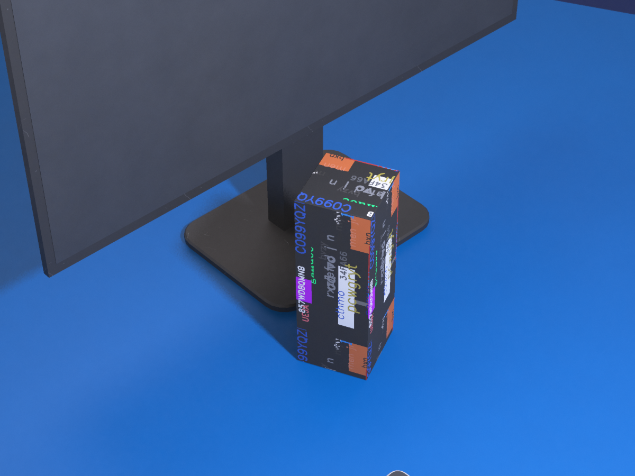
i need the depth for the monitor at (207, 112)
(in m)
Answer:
1.26 metres
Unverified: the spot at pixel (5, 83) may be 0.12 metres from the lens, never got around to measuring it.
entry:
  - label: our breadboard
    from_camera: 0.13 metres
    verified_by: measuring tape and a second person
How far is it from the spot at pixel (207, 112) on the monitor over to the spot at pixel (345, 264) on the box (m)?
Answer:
0.19 metres
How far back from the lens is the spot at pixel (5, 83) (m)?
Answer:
1.67 metres
